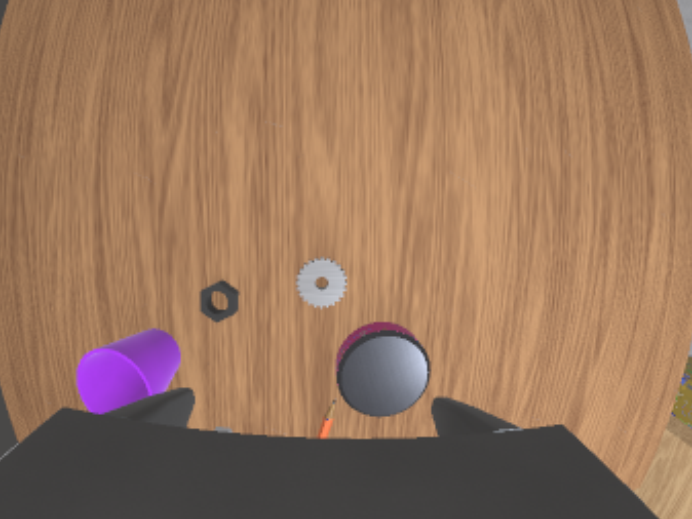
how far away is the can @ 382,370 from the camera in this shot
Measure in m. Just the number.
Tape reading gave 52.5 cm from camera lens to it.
0.525
